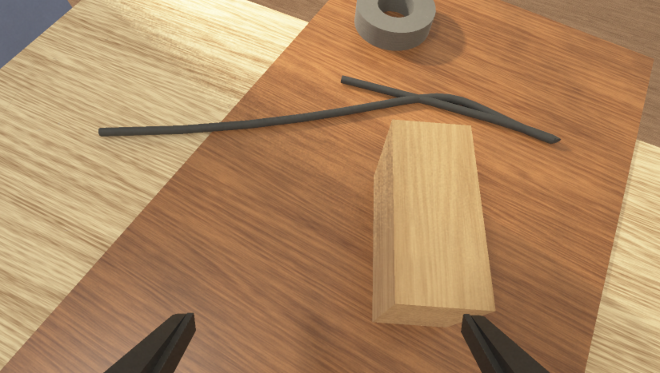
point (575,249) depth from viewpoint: 24.4 cm.
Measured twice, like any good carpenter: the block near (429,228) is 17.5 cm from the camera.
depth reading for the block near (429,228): 17.5 cm.
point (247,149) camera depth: 26.7 cm.
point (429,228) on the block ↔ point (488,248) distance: 9 cm.
